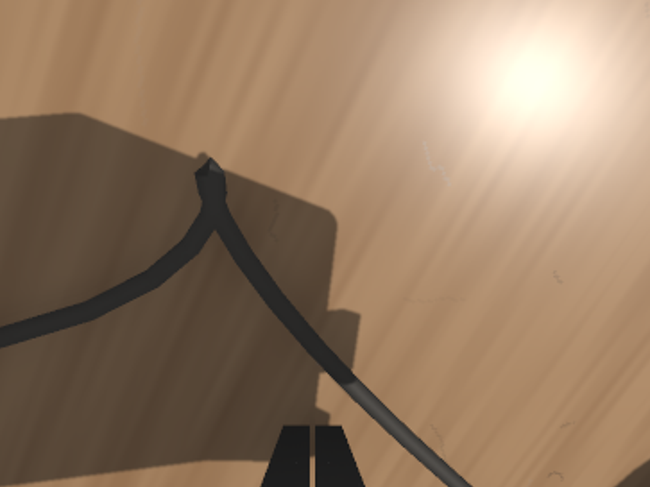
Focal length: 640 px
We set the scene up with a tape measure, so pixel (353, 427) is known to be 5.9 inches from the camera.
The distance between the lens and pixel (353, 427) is 5.9 inches.
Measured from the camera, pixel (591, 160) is 5.2 inches away.
